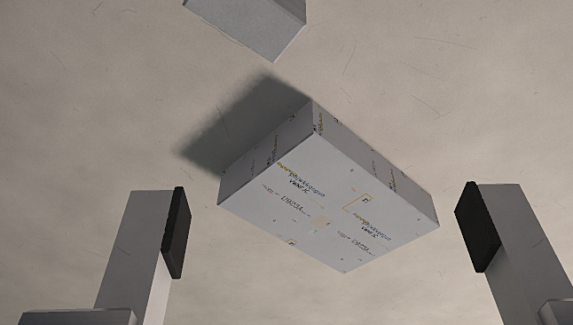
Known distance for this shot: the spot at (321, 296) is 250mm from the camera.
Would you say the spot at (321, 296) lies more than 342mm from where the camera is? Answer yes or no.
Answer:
No.
